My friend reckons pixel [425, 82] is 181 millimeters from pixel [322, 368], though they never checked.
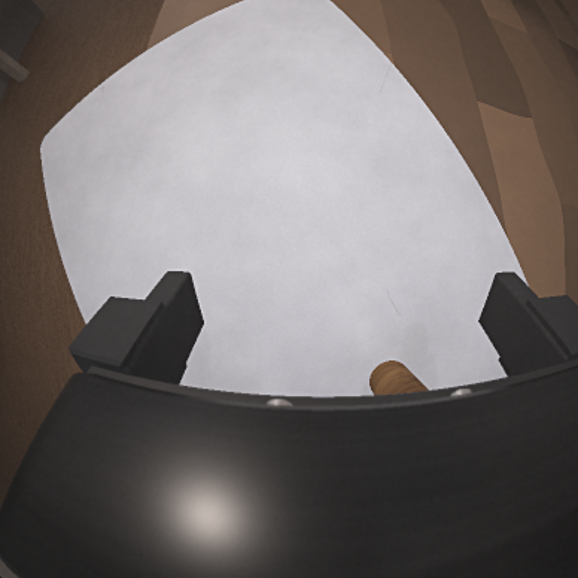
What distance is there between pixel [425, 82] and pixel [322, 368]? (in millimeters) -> 194 millimeters
